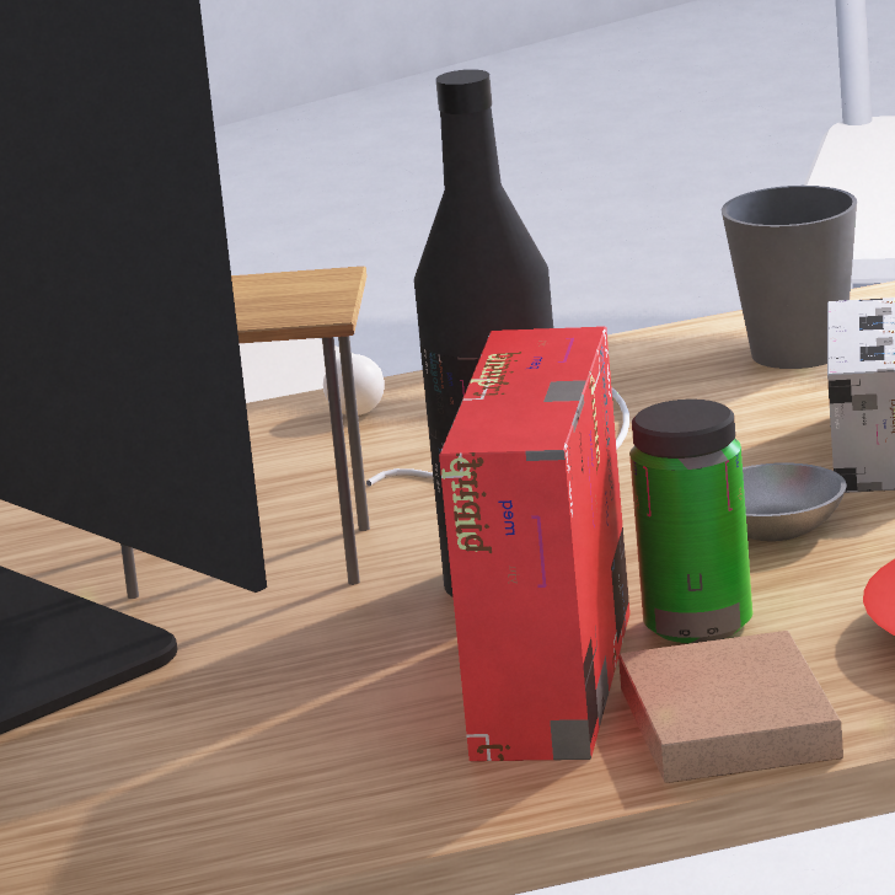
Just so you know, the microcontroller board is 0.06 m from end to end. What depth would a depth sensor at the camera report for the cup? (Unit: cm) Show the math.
Physical size ≈ 12.5 cm
Edge pixels: (789, 186), (789, 368)
Size in the image = 368 − 186 = 182 px
Focal length ≈ 4030 px
Depth = focal length × physical size ÷ size in the image = 4030 × 12.5 ÷ 182 = 276.8 cm
